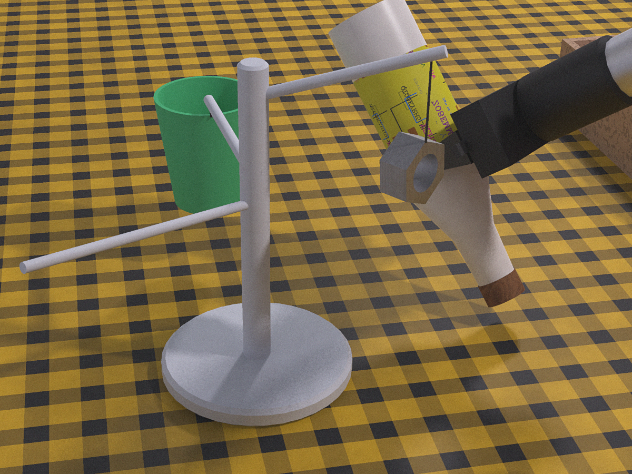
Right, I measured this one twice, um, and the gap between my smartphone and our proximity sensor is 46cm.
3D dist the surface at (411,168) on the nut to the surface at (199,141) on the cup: 21cm
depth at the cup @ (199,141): 82cm
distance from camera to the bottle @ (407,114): 79cm
